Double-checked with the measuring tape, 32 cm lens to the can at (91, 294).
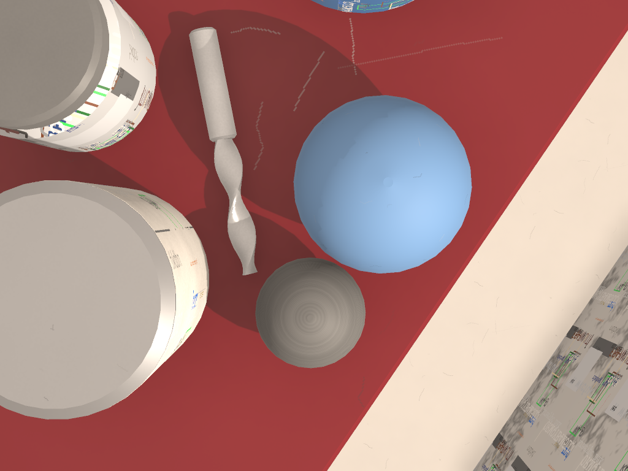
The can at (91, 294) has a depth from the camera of 32 cm.
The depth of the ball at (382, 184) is 36.2 cm.
